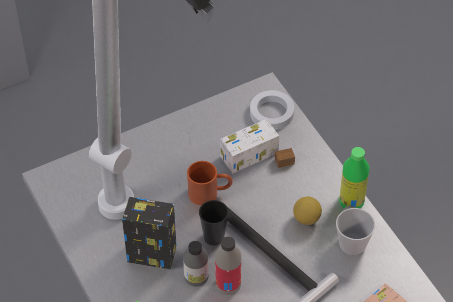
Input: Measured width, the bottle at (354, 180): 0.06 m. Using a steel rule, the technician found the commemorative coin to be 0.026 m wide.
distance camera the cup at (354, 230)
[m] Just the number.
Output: 2.78
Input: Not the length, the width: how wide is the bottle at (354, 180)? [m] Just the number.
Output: 0.06
